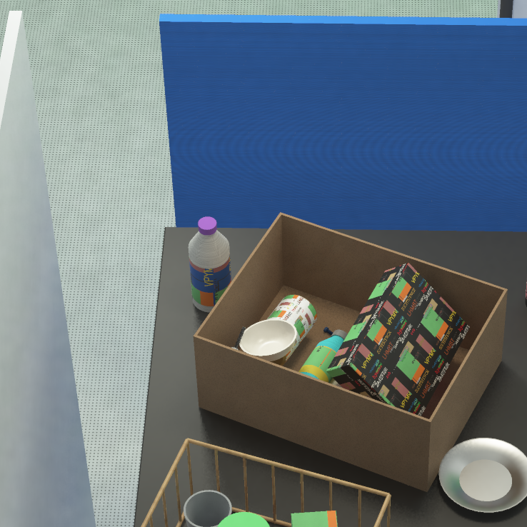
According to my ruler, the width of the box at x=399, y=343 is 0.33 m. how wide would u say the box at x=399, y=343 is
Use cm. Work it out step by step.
Actual size = 33.0 cm, as given
No estimate is needed, so the answer is 33.0 cm.
